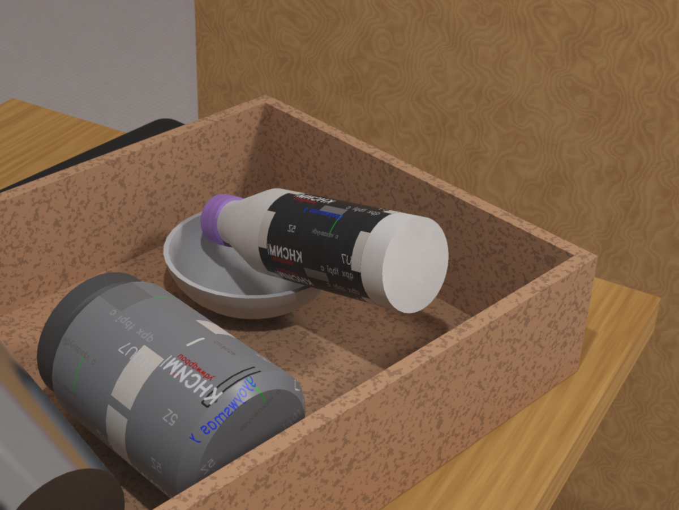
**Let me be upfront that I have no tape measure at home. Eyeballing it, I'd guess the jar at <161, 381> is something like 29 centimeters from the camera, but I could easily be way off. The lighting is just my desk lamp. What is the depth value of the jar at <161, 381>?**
53.4 centimeters

